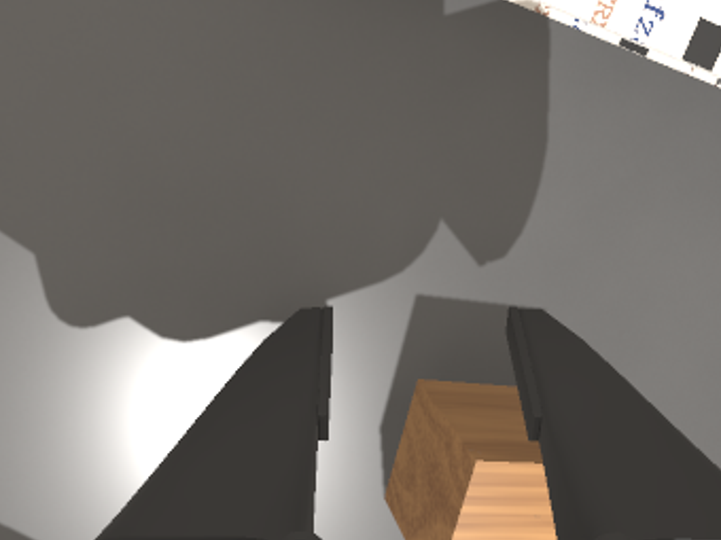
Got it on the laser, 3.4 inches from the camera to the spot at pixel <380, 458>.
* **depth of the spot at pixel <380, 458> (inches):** 3.4
